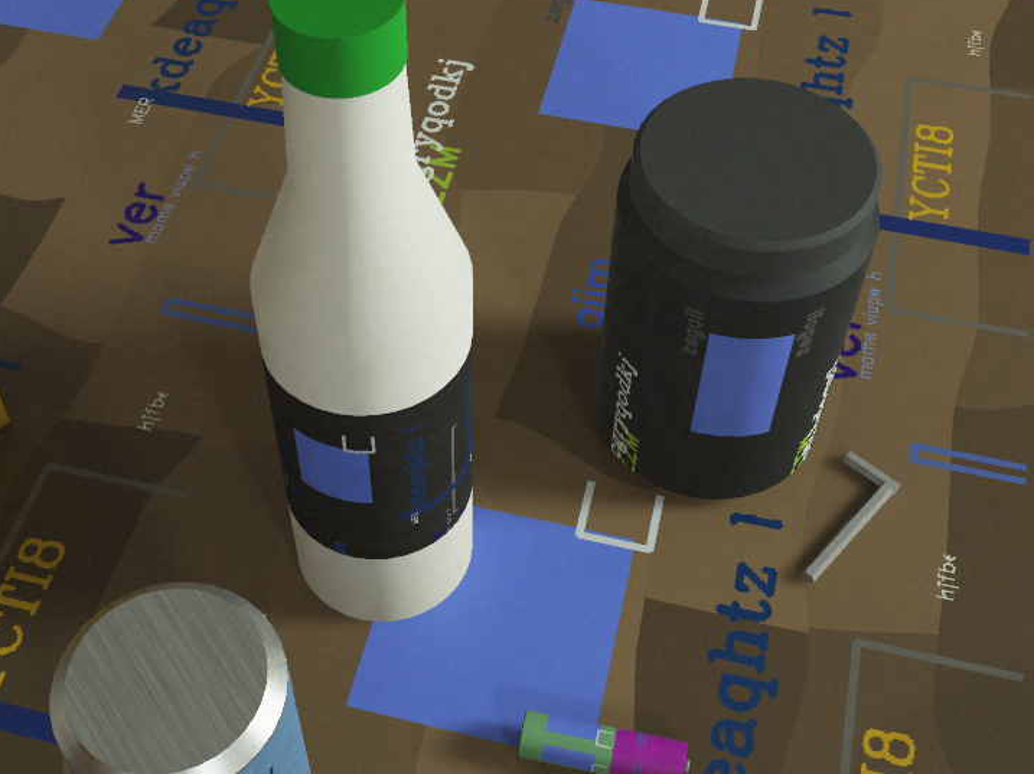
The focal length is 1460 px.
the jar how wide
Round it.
About 3 inches.
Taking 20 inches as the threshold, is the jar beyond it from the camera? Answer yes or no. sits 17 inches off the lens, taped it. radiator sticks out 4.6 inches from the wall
No.
